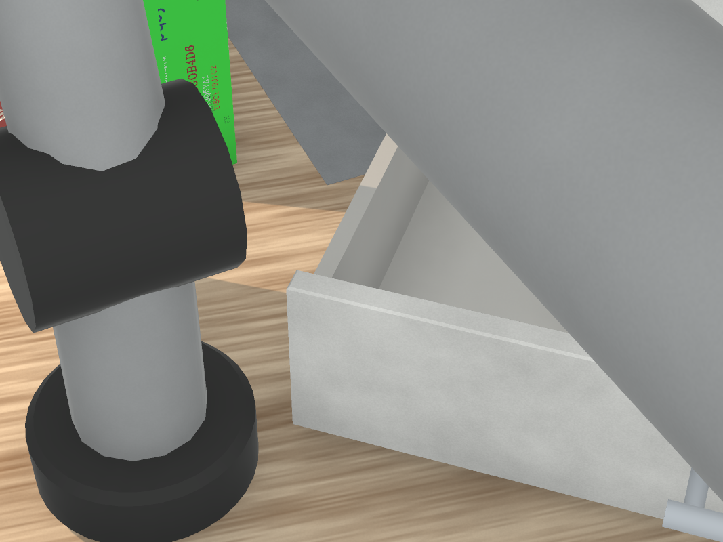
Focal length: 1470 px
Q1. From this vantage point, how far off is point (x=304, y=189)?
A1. 77.8 cm

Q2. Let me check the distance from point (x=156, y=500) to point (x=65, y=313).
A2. 10.6 cm

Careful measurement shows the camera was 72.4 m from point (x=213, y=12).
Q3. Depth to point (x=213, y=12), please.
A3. It looks closer to 72.4 cm, so I'd double-check that 72.4 m.

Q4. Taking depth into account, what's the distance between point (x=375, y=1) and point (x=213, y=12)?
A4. 46.8 cm

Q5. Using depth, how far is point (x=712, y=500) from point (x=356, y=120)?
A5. 32.2 cm

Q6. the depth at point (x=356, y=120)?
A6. 82.1 cm

